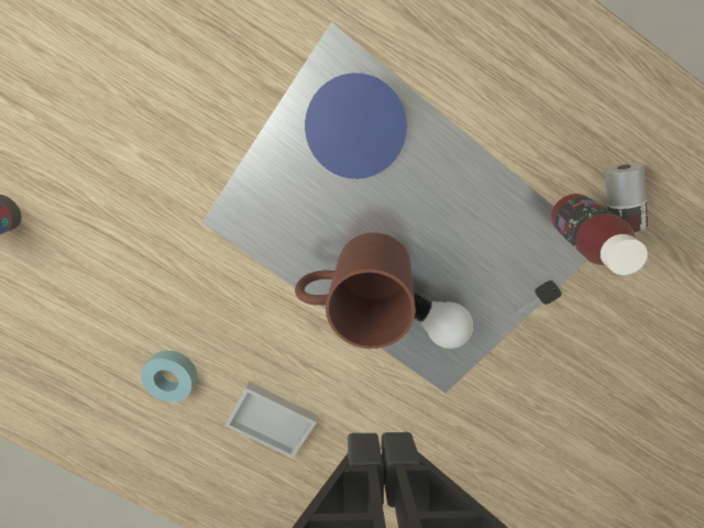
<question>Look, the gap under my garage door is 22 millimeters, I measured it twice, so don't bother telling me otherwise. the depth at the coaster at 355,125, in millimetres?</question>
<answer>around 461 millimeters</answer>
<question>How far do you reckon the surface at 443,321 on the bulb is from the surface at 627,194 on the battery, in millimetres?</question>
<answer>around 212 millimeters</answer>
